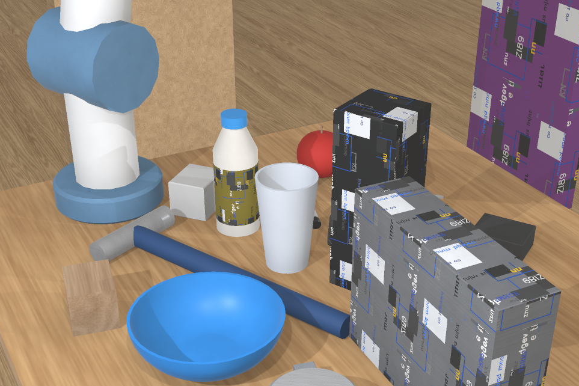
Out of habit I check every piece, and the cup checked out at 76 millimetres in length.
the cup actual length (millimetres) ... 76
